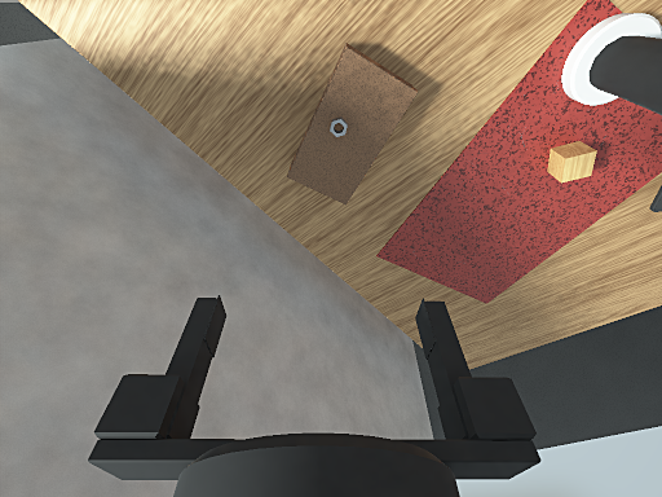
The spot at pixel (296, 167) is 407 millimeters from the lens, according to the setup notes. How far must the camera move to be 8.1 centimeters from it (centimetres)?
32.6 centimeters
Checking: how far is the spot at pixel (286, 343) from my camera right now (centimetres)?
53.8 centimeters
